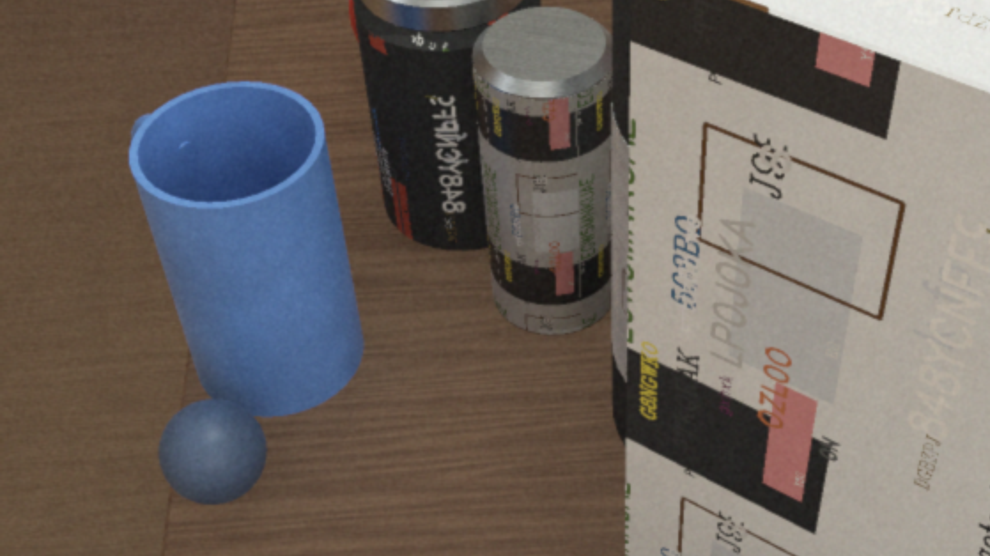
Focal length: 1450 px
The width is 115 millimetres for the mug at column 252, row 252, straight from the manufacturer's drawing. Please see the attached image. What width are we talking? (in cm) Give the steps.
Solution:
Physical span ≈ 11.5 cm (given)
Answer: 11.5 cm
